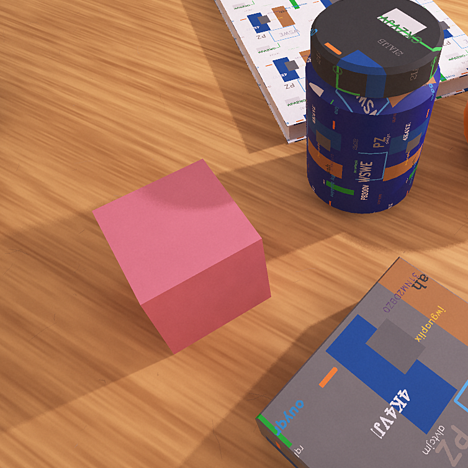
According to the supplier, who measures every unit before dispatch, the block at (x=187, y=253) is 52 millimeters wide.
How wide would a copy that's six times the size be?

312 millimeters

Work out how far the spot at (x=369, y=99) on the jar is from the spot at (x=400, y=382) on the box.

113 millimeters

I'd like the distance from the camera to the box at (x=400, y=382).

184 millimeters

